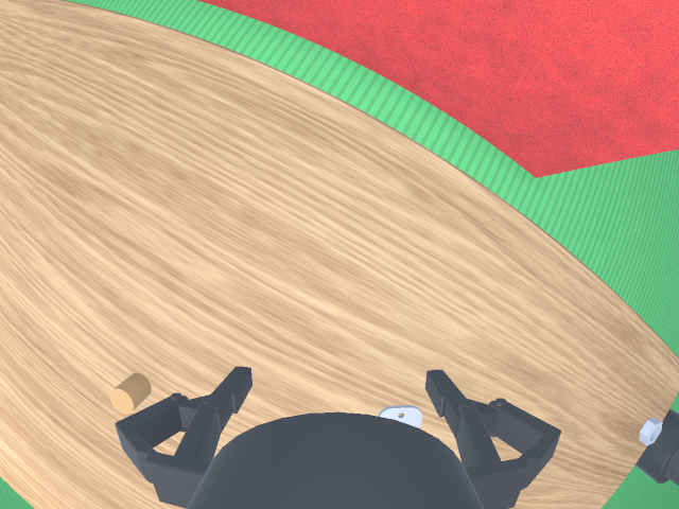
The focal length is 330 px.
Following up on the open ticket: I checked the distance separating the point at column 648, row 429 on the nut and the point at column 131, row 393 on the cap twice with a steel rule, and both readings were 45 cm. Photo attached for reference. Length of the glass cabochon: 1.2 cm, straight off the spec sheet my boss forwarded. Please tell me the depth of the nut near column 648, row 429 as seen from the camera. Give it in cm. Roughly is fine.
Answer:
20
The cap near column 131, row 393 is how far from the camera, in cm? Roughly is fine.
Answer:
16
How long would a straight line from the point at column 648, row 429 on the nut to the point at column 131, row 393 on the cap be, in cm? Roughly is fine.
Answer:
45
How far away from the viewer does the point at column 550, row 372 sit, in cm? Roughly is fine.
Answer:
19
